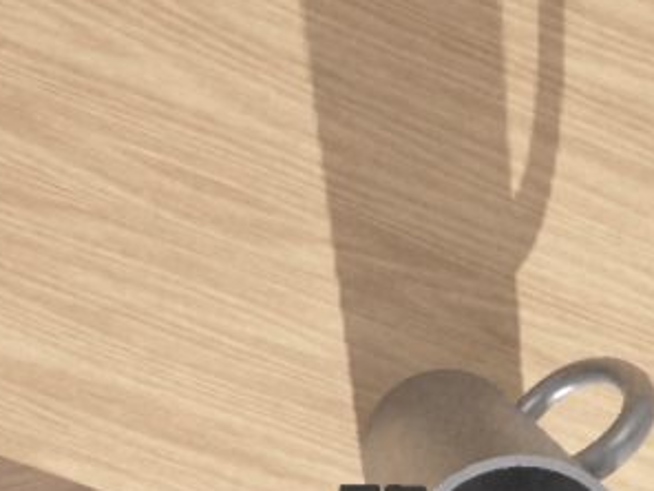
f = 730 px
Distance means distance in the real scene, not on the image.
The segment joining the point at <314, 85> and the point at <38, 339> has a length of 0.146m.
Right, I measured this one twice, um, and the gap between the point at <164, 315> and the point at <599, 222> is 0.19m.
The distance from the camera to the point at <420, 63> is 0.308m.
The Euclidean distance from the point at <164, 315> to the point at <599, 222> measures 0.19m.
